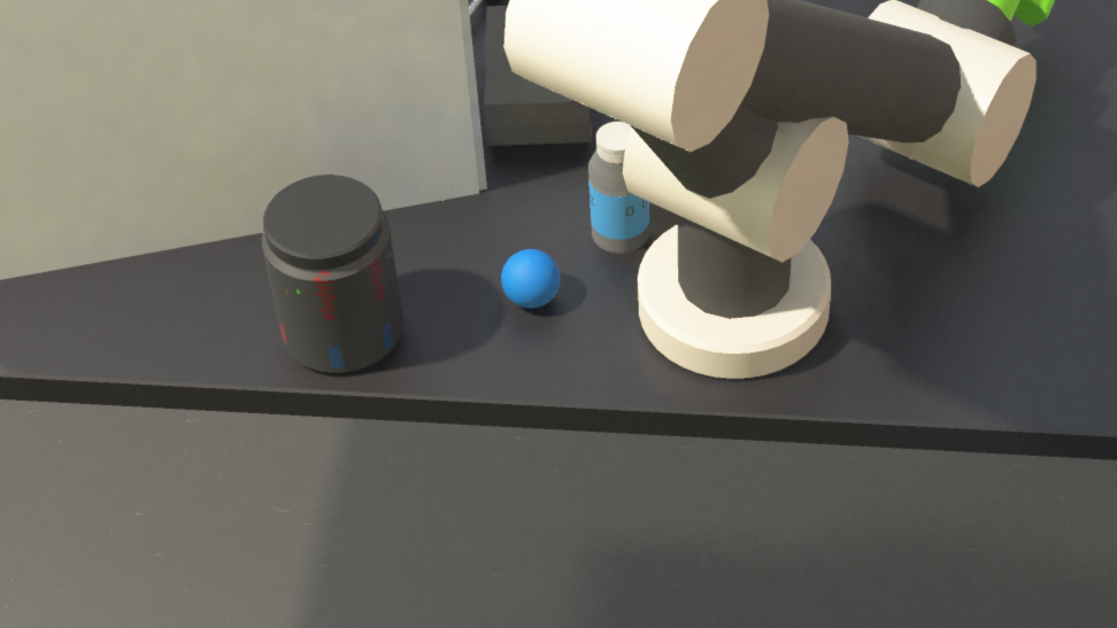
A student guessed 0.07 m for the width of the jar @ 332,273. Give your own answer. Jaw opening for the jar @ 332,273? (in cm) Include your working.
Depth ≈ 149.7 cm
Endpoints: (270, 283), (395, 264)
Apparent span = √((395 - 270)² + (283 - 264)²) = 126 px
Focal length ≈ 2180 px
Real span = depth · apparent span / focal length = 149.7 · 126 / 2180 = 8.7 cm
